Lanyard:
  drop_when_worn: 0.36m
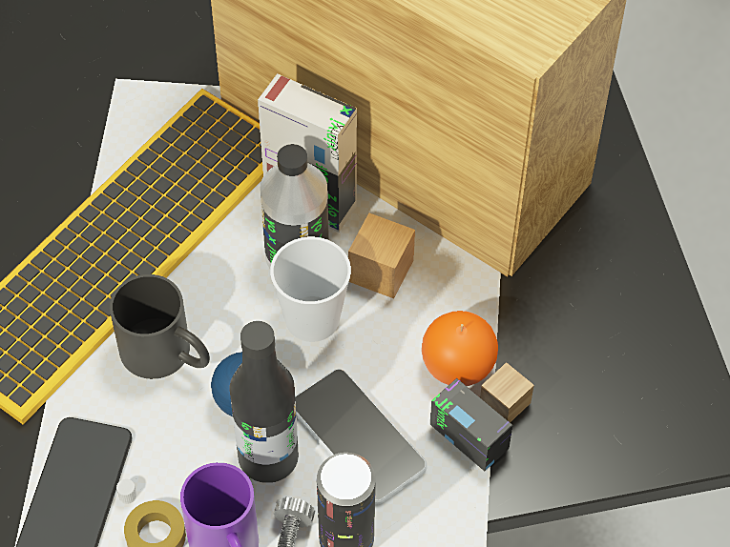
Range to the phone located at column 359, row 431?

1.71m

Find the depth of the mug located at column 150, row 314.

1.78m

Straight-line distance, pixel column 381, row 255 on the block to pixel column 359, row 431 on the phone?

0.18m

